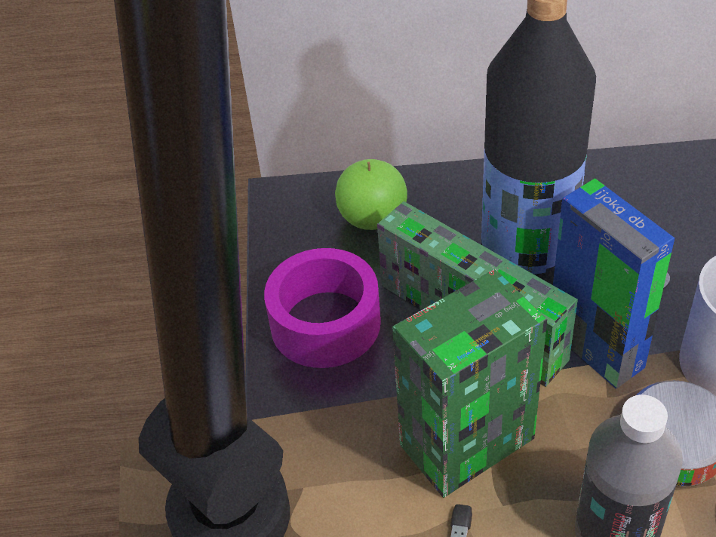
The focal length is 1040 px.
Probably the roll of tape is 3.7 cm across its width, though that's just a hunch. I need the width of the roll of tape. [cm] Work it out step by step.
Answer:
Depth ≈ 91.7 cm
Edges: (267, 314), (379, 301)
Span in pixels = √((379 - 267)² + (314 - 301)²) = 113 px
Real span = depth × span in pixels / focal length = 91.7 × 113 / 1040 = 10.0 cm
